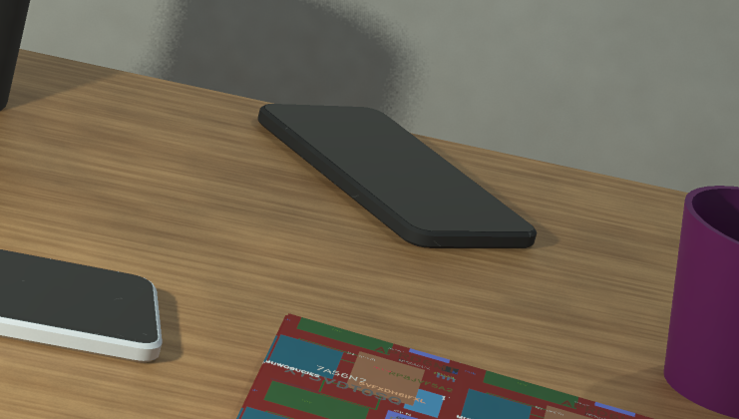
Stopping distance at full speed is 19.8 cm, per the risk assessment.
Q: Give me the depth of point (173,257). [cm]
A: ~130.1 cm.
